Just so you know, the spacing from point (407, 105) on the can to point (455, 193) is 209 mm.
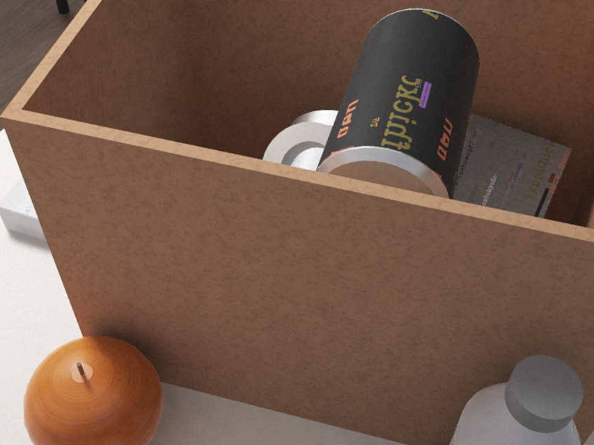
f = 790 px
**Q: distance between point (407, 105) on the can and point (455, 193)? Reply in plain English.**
209 mm, as you mentioned.

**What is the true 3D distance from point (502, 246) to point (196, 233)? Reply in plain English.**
Straight line: 174 mm.

